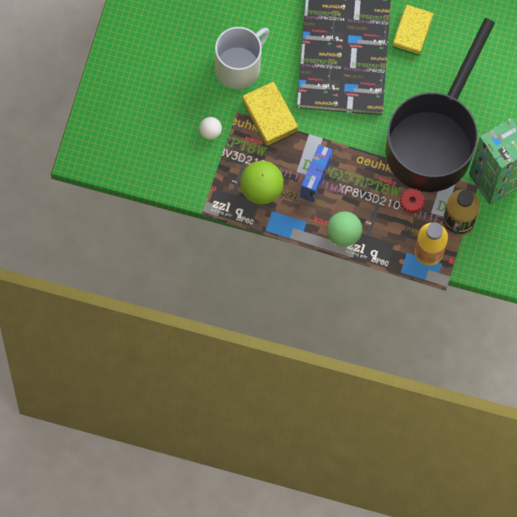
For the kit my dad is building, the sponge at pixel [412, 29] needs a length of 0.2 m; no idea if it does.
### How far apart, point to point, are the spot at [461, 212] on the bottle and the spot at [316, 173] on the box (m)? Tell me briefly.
Roughly 0.3 m in a straight line.

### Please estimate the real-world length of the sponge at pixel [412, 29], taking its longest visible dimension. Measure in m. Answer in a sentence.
It measures roughly 0.1 m.

